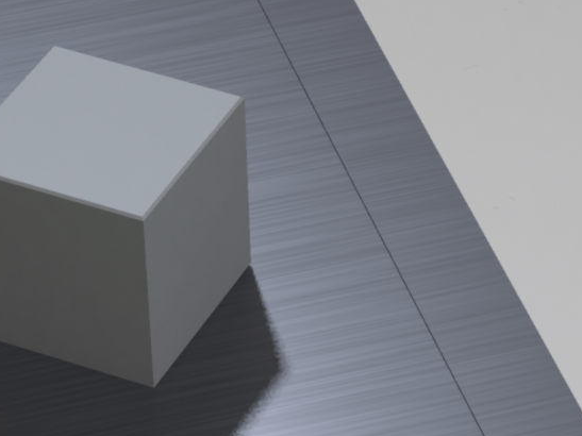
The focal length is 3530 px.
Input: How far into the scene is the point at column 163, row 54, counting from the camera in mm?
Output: I'd say 623 millimeters.
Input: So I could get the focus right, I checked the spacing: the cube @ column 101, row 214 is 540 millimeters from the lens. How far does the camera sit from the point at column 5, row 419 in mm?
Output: 553 millimeters.
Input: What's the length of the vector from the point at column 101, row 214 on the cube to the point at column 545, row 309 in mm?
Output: It comes to 1820 millimeters.
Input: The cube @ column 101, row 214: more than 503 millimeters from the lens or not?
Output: Yep
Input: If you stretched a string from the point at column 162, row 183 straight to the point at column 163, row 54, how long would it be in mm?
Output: 89 millimeters
